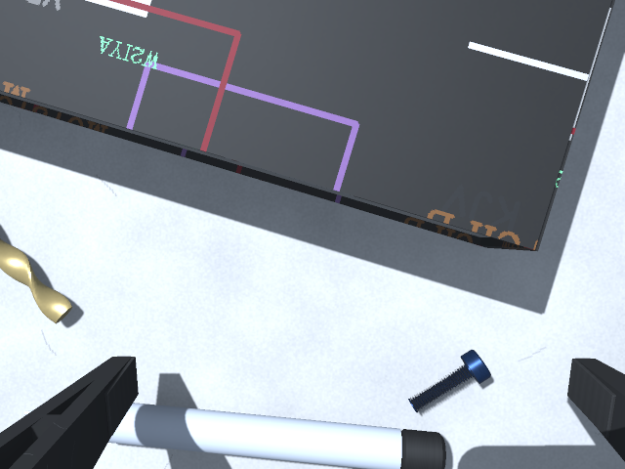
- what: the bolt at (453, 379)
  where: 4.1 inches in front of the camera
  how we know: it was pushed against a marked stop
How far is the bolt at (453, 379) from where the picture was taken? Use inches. 4.1 inches
